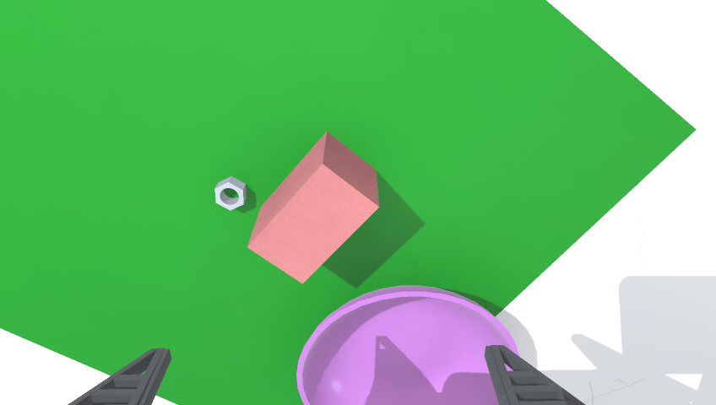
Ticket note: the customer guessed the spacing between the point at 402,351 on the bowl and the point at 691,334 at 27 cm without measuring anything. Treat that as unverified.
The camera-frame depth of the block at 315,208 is 20.3 cm.
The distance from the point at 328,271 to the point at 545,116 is 12.8 cm.
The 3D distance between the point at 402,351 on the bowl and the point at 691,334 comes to 16.3 cm.
